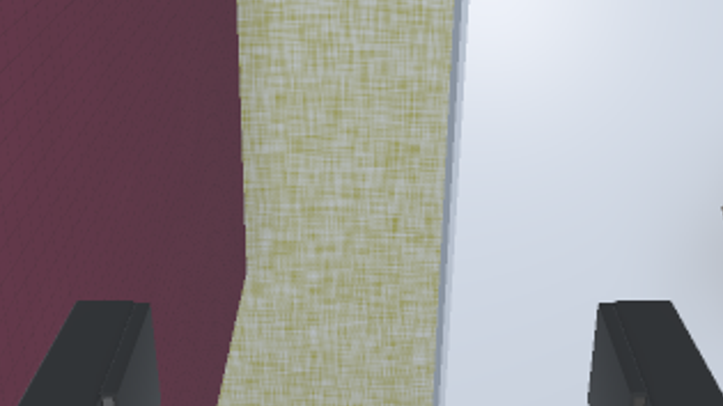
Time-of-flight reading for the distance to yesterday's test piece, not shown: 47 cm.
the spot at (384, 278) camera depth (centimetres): 125
